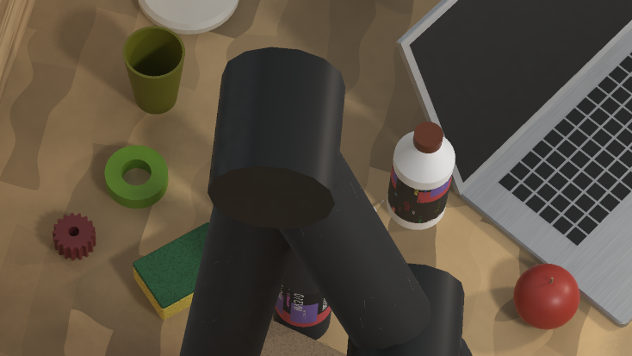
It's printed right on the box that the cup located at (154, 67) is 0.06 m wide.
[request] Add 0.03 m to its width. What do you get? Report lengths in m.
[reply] 0.09 m.
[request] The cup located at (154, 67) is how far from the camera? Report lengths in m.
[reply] 2.4 m.
